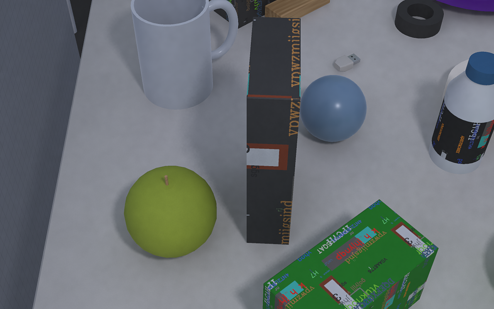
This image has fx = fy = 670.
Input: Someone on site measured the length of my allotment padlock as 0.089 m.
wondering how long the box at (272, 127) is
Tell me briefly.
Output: around 0.199 m
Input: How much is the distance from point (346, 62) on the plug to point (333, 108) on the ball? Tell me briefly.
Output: Around 0.134 m.
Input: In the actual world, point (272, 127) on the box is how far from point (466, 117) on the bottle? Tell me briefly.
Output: 0.212 m
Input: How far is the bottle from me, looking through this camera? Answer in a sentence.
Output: It's roughly 0.602 m from the lens.
